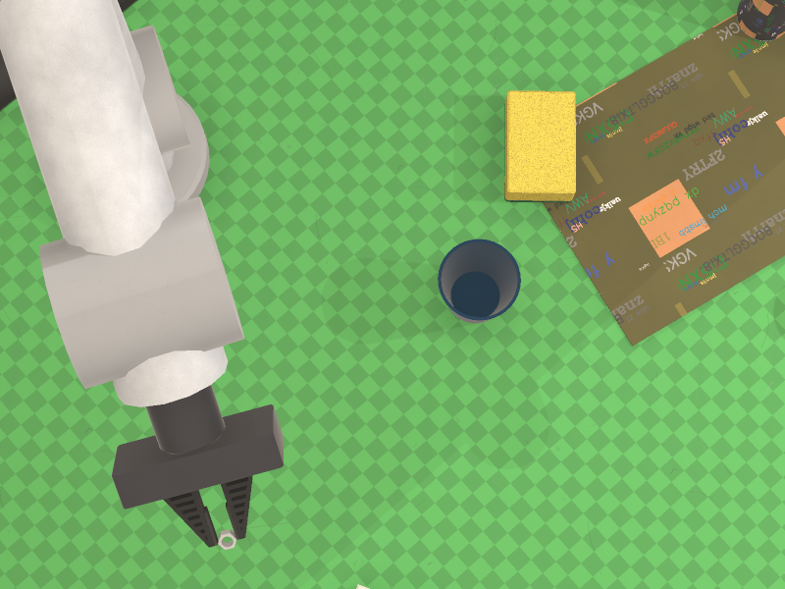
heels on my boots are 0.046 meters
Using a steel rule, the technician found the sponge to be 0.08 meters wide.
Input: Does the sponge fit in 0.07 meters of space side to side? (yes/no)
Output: no
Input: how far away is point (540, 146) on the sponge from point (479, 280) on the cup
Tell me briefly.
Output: From point (479, 280) on the cup to point (540, 146) on the sponge it is 0.17 meters.
